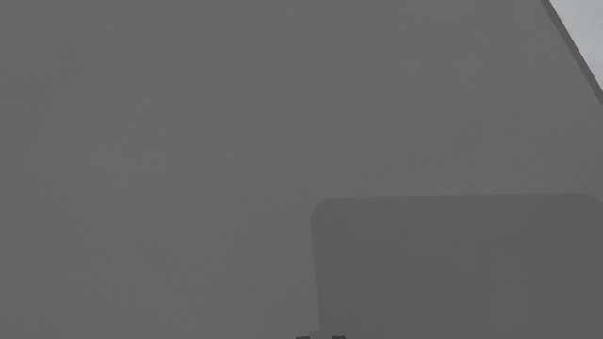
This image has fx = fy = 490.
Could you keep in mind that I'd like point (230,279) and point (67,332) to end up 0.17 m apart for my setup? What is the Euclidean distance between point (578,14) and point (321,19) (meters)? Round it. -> 0.9
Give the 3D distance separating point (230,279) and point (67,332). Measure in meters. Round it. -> 0.05
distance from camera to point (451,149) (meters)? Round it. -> 0.1
